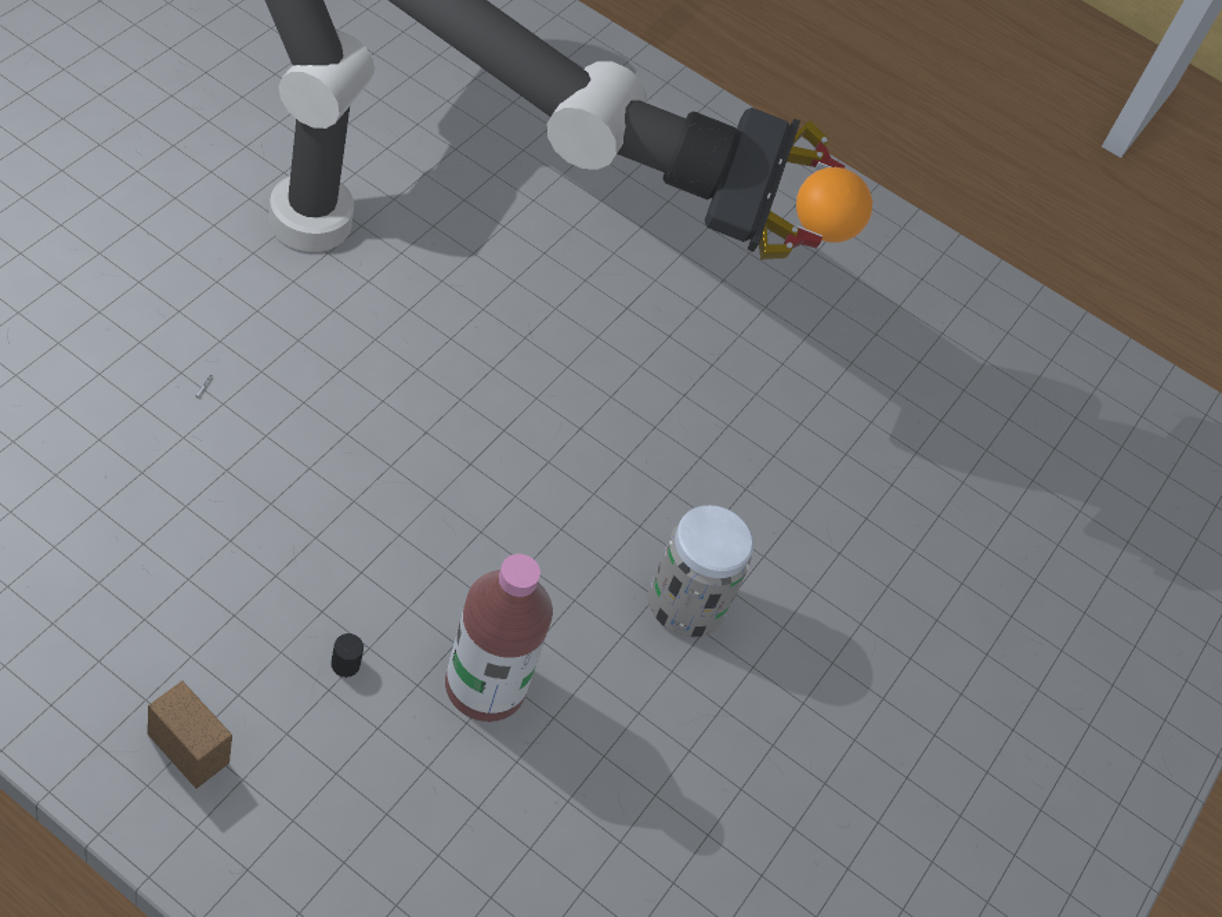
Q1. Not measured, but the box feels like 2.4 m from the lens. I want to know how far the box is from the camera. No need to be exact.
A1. 1.4 m.

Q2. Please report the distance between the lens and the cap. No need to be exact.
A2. The cap sits about 1.5 m away.

